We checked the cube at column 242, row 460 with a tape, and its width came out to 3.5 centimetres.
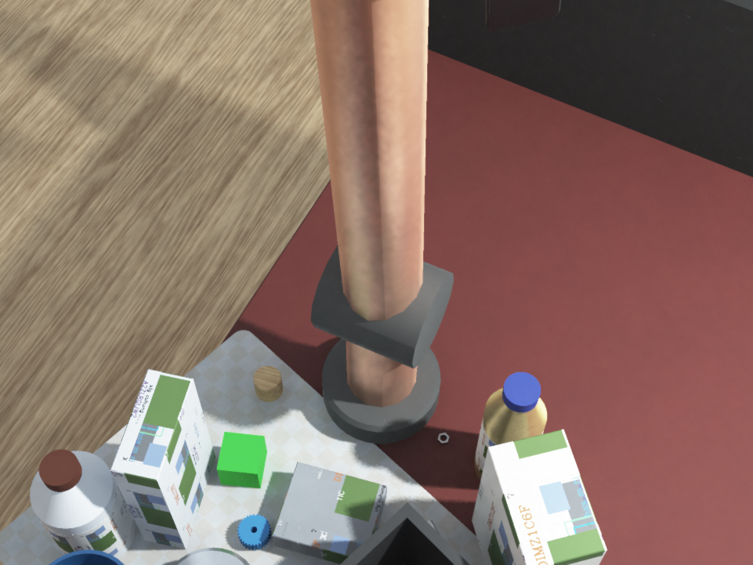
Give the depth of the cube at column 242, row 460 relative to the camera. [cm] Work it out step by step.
Physical size ≈ 3.5 cm (given)
Opposite edges: (220, 457), (265, 462)
Size in the image = sqrt((265 - 220)^2 + (462 - 457)^2) = 45 px
Focal length ≈ 1170 px
Distance from the camera = focal length * physical size / size in the image = 1170 * 3.5 / 45 = 91.0 cm
